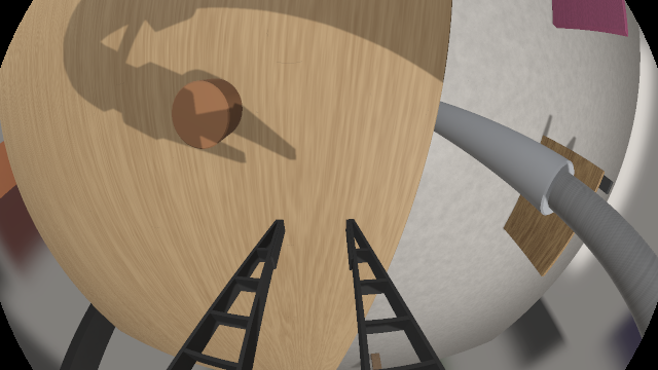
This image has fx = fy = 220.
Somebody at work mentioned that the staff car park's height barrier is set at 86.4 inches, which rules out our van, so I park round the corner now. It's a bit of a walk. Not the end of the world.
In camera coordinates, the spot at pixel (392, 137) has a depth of 6.6 inches.
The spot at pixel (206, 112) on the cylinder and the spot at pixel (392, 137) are 5.6 inches apart.
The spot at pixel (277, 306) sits 11.4 inches from the camera.
